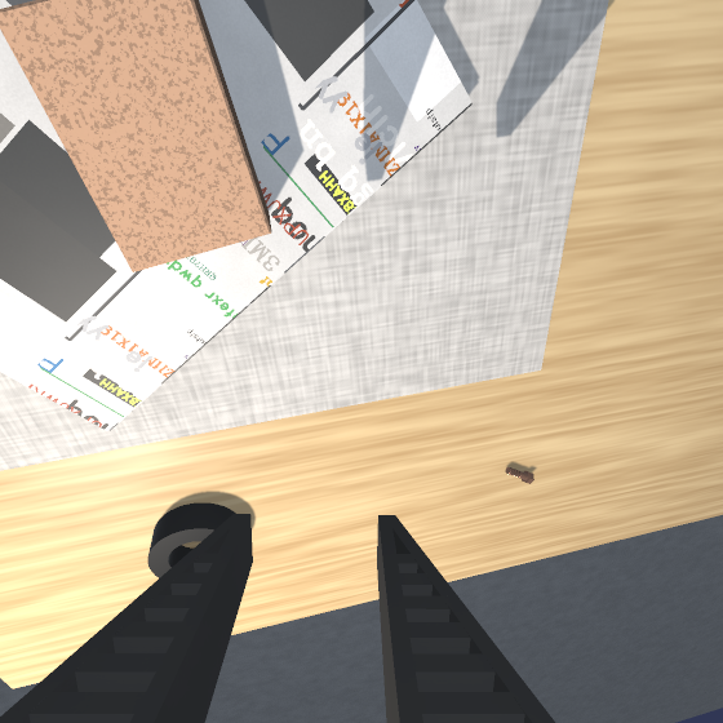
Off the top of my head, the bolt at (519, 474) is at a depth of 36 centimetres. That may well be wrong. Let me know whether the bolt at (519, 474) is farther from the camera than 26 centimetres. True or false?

True

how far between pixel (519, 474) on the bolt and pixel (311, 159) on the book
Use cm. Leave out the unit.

25

